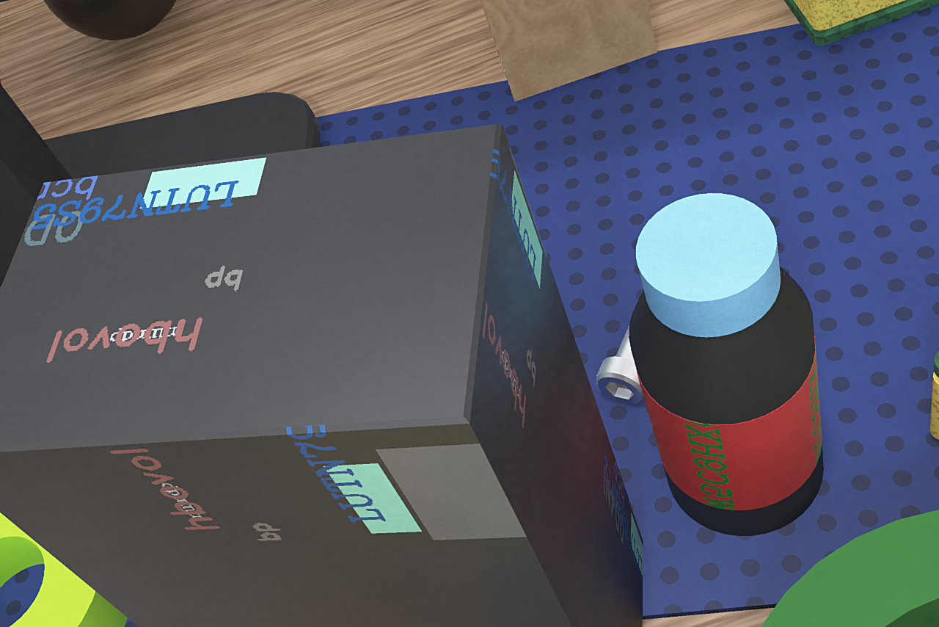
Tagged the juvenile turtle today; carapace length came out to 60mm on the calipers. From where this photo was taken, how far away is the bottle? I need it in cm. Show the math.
Actual span ≈ 4.1 cm
Endpoints: (637, 373), (816, 356)
Span in pixels = √((816 - 637)² + (373 - 356)²) = 180 px
Focal length ≈ 1190 px
Distance from the camera = focal length · actual span / span in pixels = 1190 · 4.1 / 180 = 27.1 cm
